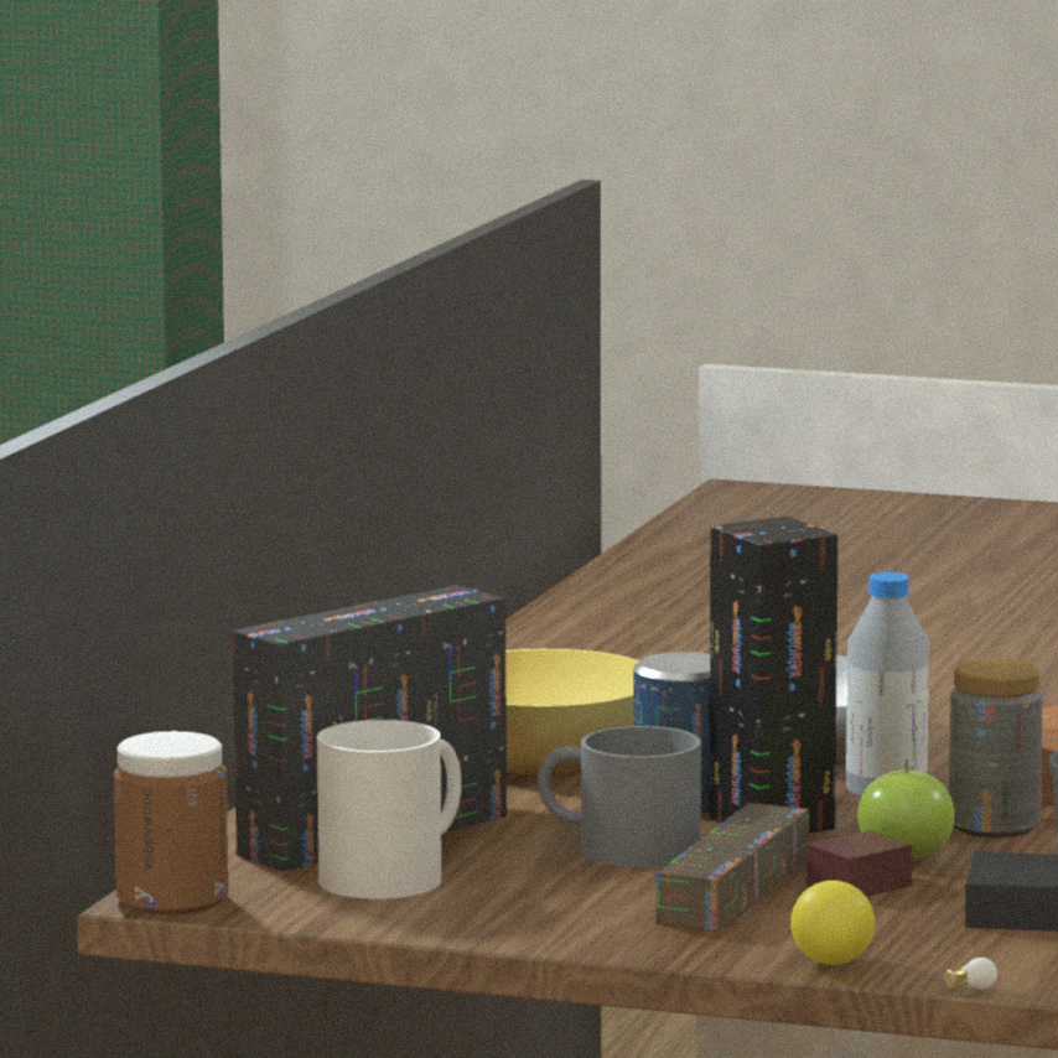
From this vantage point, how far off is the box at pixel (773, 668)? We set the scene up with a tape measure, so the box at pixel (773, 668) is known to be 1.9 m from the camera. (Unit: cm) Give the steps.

Distance: about 190.0 cm, as given
Answer: 190.0 cm
